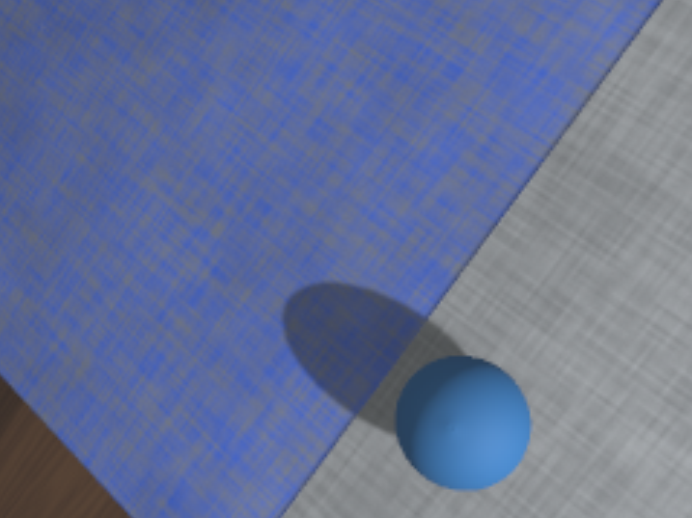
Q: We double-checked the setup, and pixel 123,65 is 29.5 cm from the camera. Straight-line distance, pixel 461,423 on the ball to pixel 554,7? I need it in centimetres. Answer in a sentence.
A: It comes to 14.2 cm.
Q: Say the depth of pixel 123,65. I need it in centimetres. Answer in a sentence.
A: It's 29.5 cm, as stated.
